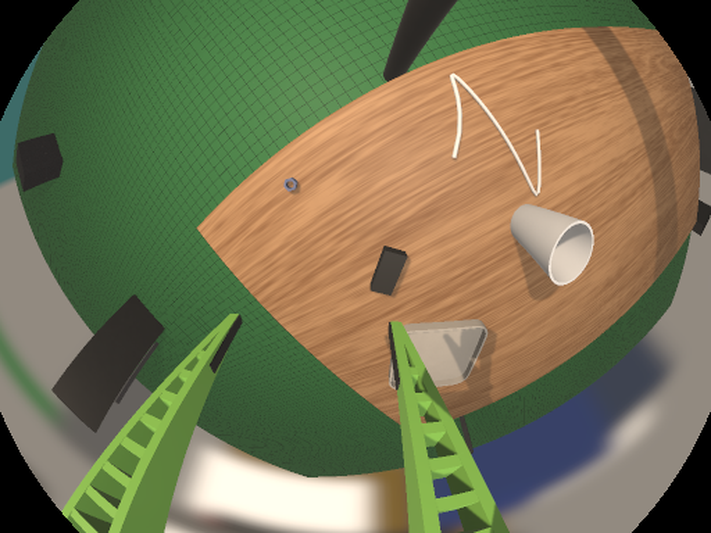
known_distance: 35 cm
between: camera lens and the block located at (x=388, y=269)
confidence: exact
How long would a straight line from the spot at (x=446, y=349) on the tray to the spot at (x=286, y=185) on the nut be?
42.9 cm
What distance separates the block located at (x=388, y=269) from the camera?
That's 35 cm.
